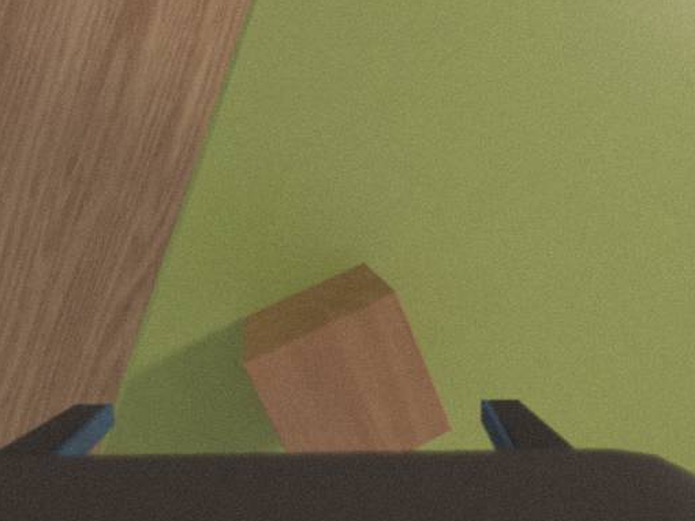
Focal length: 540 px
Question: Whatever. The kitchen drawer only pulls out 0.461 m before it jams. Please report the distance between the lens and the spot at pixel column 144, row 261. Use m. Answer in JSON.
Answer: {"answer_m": 1.102}

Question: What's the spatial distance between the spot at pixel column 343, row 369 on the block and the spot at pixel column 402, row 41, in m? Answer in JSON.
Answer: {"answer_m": 0.112}

